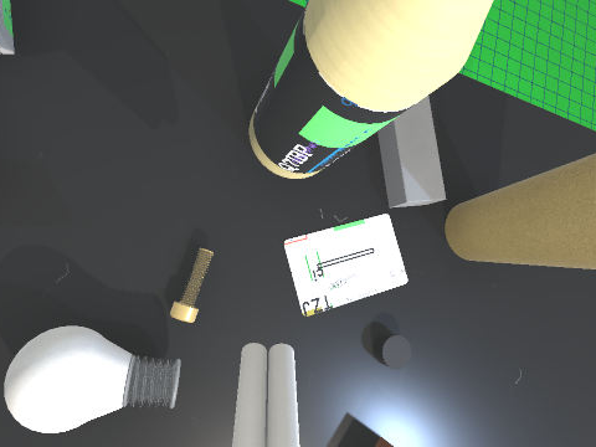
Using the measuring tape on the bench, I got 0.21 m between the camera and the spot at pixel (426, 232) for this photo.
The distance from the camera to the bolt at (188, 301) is 0.156 m.
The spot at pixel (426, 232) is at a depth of 0.21 m.
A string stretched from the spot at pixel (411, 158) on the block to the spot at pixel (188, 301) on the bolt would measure 0.13 m.
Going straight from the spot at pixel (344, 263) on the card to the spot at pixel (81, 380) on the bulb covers 0.125 m.
